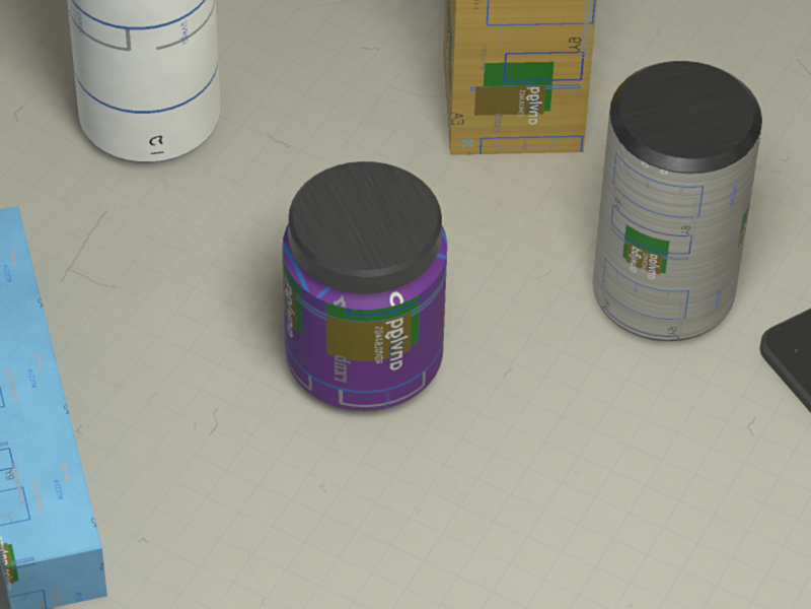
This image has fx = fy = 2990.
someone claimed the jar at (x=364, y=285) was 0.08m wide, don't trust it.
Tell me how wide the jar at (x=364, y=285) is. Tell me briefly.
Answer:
Close to 0.07m.
